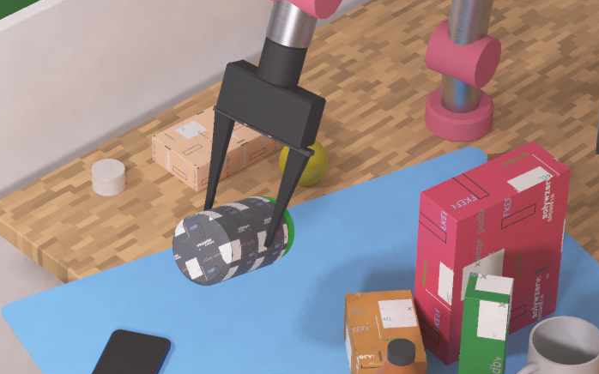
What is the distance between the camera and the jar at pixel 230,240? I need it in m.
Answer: 2.57 metres.
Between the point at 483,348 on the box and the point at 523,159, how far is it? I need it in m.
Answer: 0.24 metres.
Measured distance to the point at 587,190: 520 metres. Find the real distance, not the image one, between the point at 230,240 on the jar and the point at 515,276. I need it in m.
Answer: 0.34 metres.
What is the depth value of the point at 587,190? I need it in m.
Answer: About 2.95 metres, going by the photo. Is 520 metres a typo?
